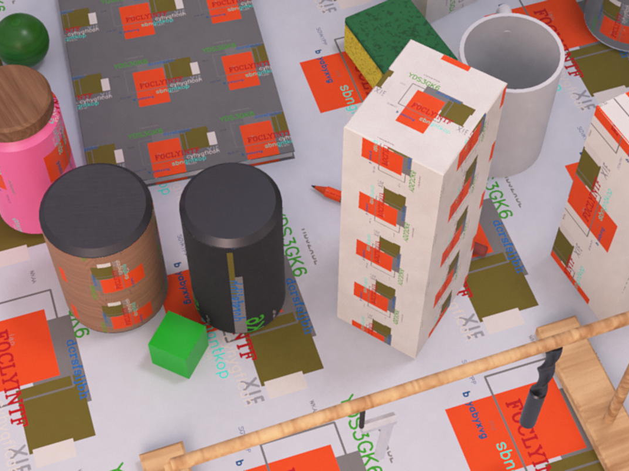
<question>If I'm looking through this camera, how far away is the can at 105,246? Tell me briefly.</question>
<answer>787 millimetres, roughly.</answer>
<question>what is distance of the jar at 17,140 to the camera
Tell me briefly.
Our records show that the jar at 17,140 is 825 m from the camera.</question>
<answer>It looks closer to 825 millimetres, so I'd double-check that 825 m.</answer>
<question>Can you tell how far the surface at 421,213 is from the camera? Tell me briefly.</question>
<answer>Roughly 721 millimetres from the viewpoint.</answer>
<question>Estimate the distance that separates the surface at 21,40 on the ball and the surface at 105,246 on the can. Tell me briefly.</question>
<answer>265 millimetres or so.</answer>
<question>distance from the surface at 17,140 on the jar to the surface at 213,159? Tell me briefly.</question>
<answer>Around 171 millimetres, point to point.</answer>
